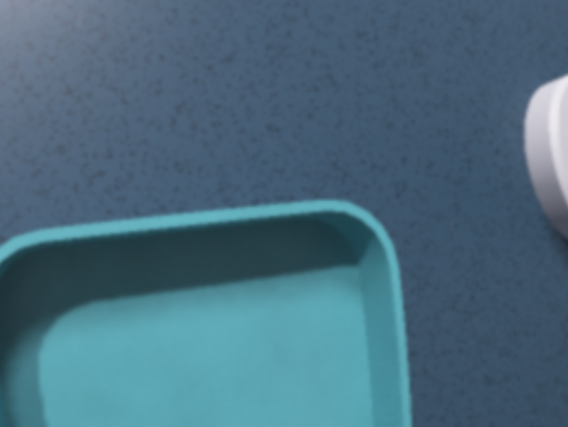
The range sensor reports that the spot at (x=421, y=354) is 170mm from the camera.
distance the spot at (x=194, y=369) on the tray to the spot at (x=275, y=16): 117mm.
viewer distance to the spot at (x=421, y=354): 170mm.
